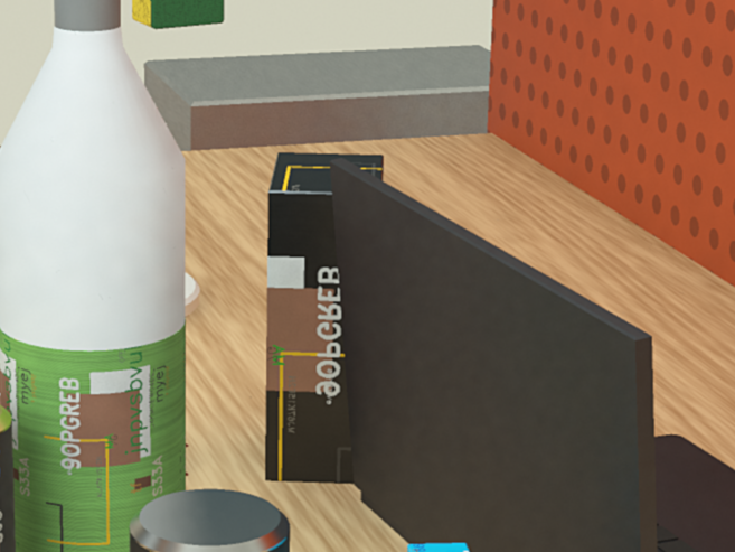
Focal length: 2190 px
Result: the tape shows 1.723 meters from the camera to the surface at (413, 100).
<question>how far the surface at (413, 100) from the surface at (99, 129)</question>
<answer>1.001 meters.</answer>
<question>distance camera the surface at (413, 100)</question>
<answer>1.723 meters.</answer>
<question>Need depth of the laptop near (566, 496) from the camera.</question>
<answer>0.741 meters.</answer>
